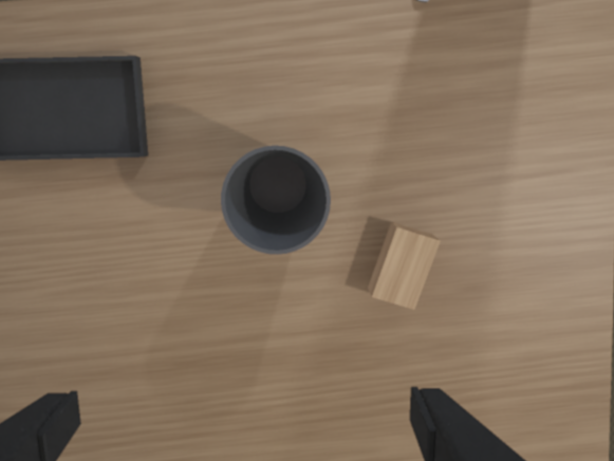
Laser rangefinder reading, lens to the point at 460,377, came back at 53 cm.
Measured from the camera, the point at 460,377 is 53 cm away.
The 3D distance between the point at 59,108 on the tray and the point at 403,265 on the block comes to 31 cm.
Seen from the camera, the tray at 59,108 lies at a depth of 46 cm.
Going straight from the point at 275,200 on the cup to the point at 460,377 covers 24 cm.
